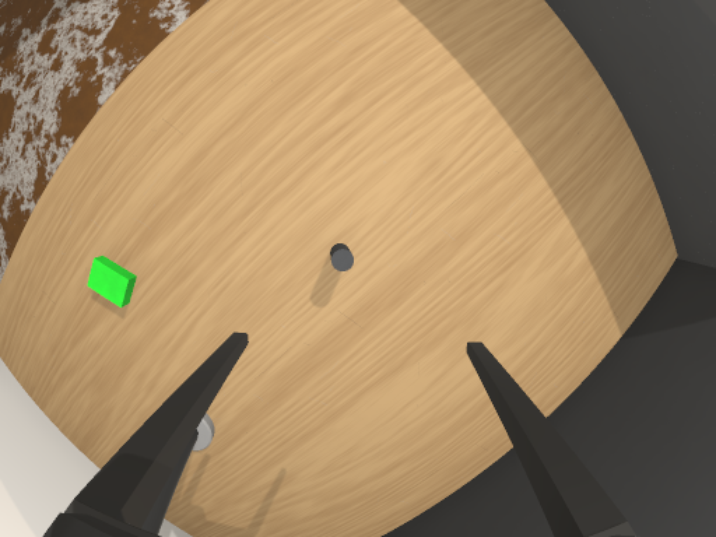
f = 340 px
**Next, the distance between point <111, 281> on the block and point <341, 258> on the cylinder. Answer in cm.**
Approximately 32.8 centimetres

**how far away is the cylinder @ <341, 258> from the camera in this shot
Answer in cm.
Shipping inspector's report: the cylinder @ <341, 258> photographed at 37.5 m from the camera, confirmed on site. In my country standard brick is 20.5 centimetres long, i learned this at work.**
I think there's been a mix-up: it looks like 37.5 centimetres, not 37.5 m.

